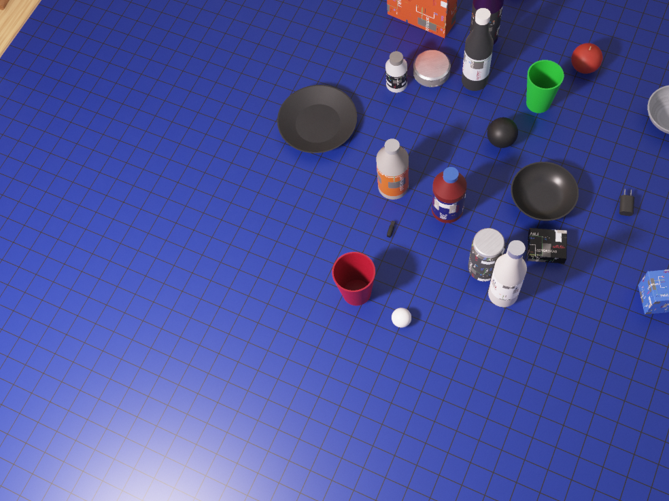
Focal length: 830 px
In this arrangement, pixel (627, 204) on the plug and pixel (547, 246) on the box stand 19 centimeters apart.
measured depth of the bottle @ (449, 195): 161 centimeters.
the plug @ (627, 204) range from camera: 167 centimeters.
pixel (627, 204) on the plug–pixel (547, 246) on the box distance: 19 centimeters.
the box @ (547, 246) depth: 164 centimeters.
